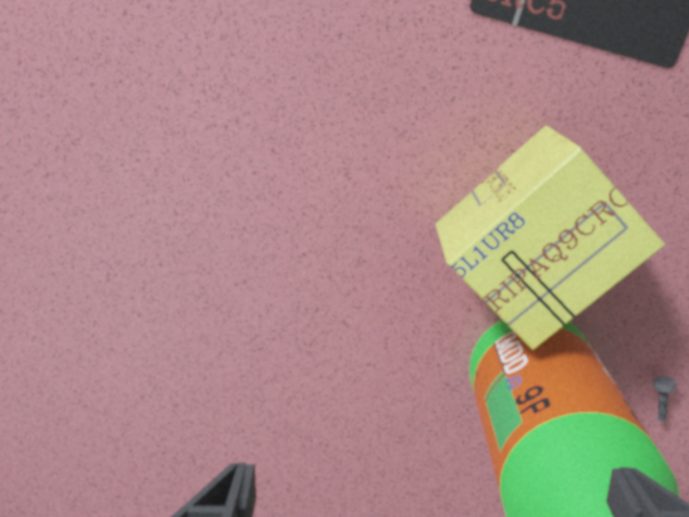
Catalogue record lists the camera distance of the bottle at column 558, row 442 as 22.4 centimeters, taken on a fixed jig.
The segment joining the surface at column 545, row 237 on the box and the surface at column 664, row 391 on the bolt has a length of 12 centimeters.
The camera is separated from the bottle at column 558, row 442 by 22.4 centimeters.
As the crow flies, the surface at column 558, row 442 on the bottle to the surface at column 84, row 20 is 23.9 centimeters.
